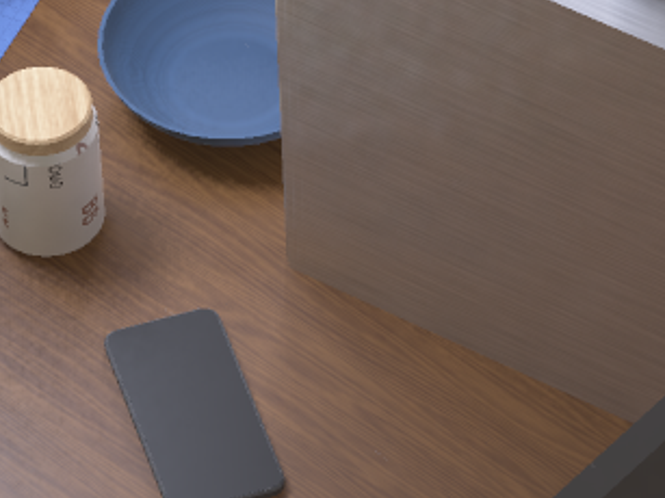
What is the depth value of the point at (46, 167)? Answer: 427cm
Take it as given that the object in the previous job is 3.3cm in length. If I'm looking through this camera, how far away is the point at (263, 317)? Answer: 431cm
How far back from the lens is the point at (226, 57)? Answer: 445cm
